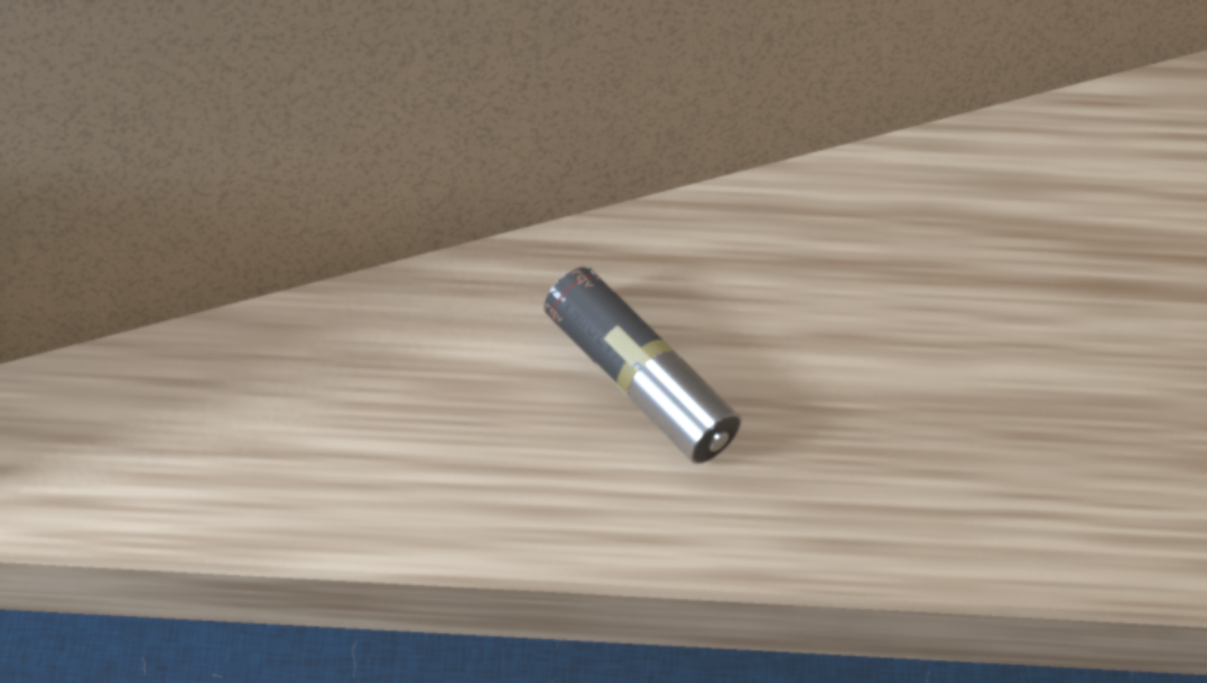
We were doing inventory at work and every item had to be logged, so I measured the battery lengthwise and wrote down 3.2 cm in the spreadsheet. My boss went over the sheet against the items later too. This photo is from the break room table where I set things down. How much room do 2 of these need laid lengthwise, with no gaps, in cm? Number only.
6.4
